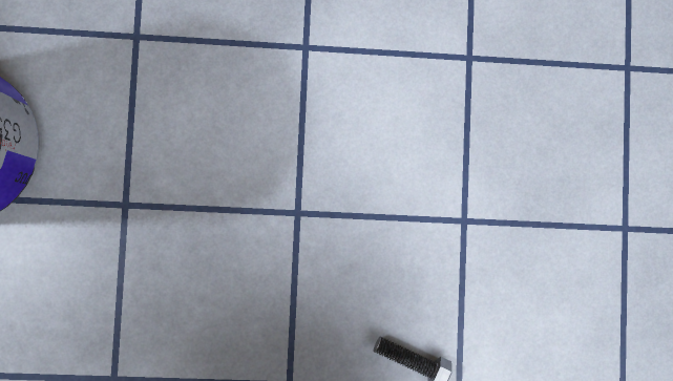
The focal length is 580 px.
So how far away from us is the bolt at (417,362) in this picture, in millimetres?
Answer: Approx. 189mm.
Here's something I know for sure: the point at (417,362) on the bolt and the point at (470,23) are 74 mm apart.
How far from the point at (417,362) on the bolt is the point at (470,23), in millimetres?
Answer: 74mm.
